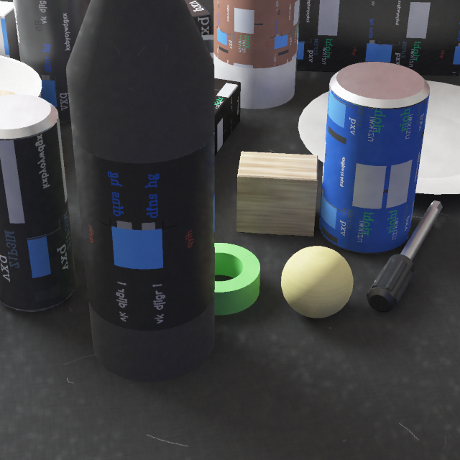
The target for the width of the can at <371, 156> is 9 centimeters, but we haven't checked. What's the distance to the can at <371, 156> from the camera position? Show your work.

Actual size: about 6.4 cm
Edges: (324, 154), (419, 162)
Apparent size = sqrt((419 - 324)^2 + (162 - 154)^2) = 95 px
Focal length: about 930 px
Depth = focal length * actual size / apparent size = 930 * 6.4 / 95 = 62.7 cm
